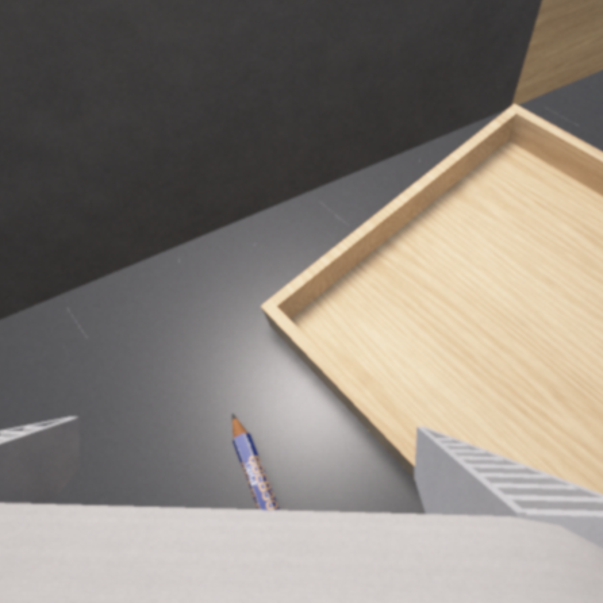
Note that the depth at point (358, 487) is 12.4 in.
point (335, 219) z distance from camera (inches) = 16.6
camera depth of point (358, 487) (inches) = 12.4
